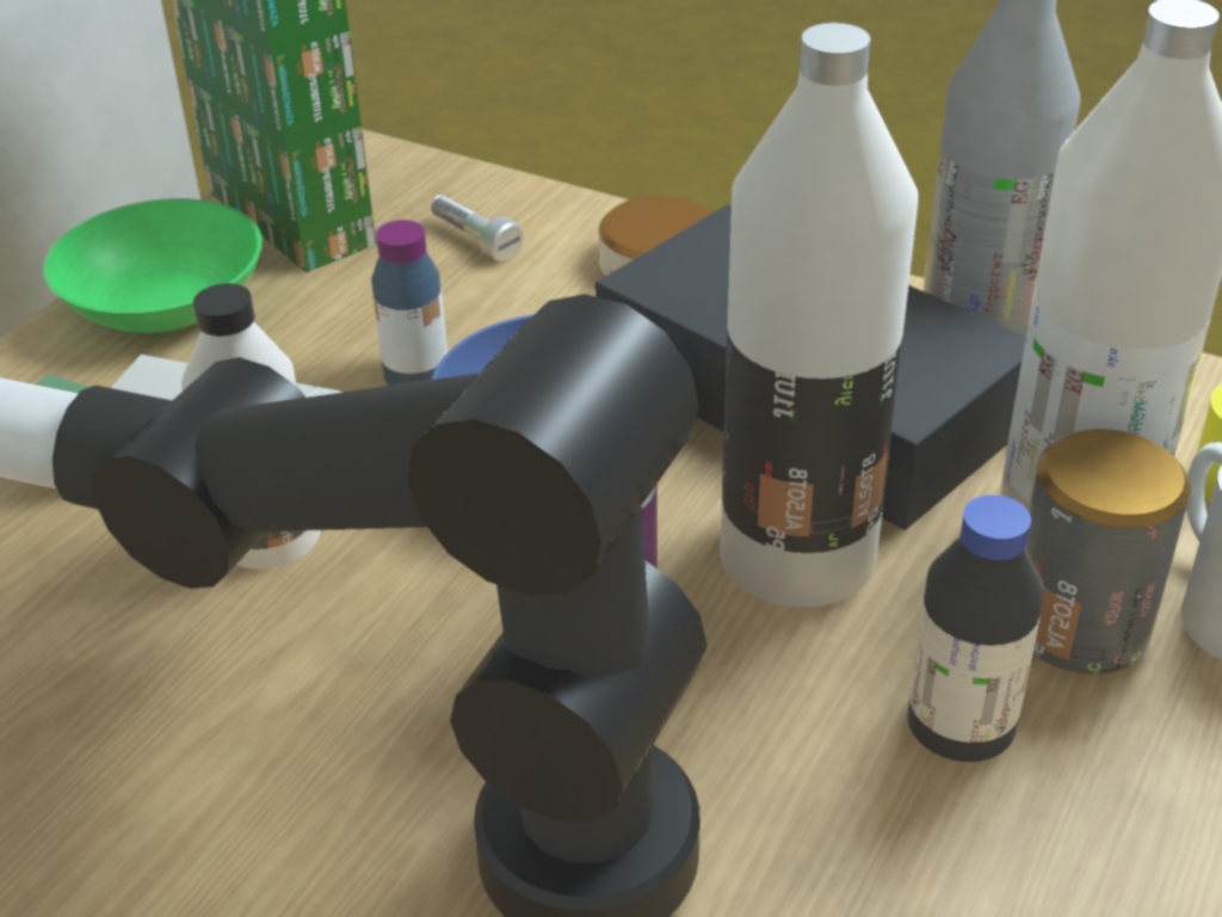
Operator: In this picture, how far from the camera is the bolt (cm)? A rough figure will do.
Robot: 115 cm
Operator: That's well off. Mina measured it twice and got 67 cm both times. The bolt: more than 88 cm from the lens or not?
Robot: no
